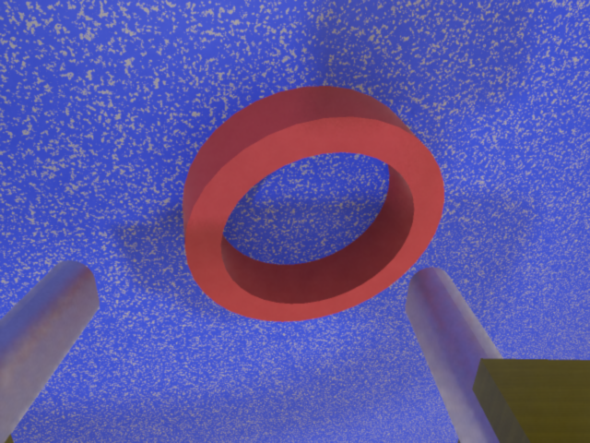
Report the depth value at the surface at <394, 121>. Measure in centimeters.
13.6 centimeters.
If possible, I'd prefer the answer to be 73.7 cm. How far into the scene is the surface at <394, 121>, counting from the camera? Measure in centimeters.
13.6 centimeters.
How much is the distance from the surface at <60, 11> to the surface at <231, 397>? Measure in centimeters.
23.2 centimeters.
